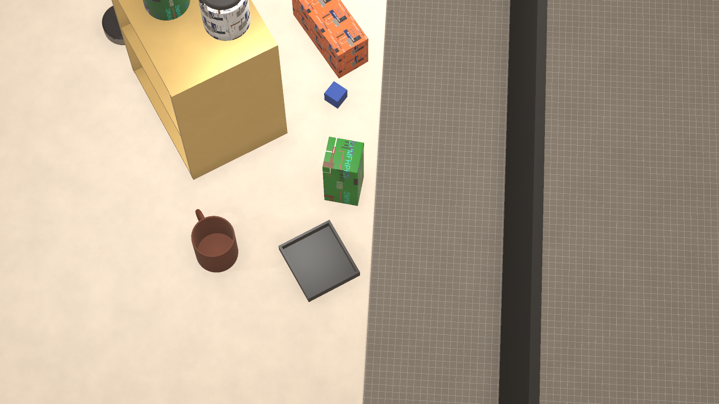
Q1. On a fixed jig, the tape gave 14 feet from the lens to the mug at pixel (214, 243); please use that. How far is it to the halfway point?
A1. That would be 7 feet.

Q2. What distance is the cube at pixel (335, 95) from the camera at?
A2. That's 14.4 feet.

